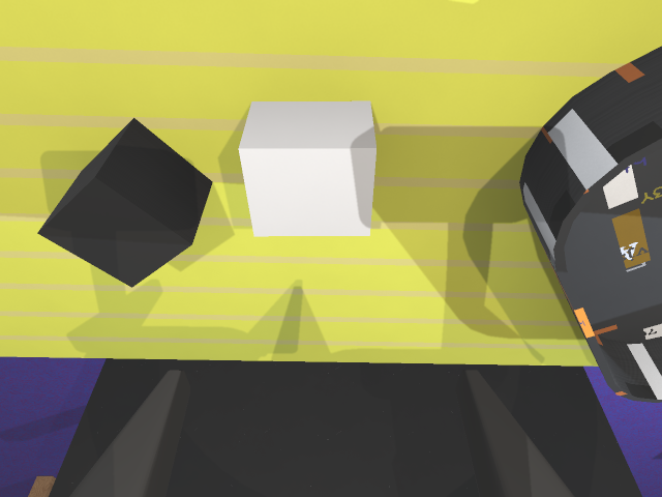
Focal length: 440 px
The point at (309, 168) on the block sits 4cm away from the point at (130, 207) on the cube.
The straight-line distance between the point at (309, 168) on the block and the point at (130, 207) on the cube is 4cm.
